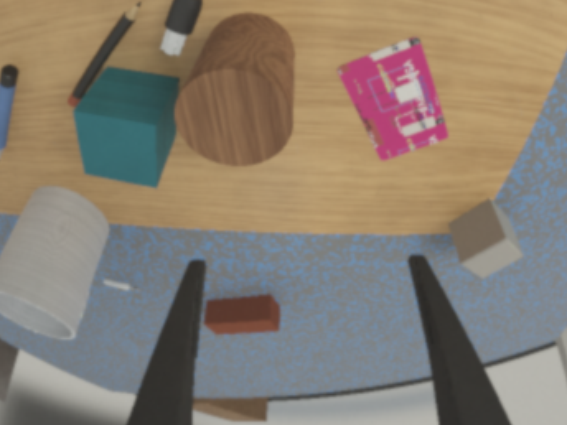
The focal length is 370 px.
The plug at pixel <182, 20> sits 17.2 cm from the camera.
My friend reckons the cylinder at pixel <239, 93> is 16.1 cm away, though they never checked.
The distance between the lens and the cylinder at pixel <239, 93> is 14.6 cm.
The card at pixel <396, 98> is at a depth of 22 cm.
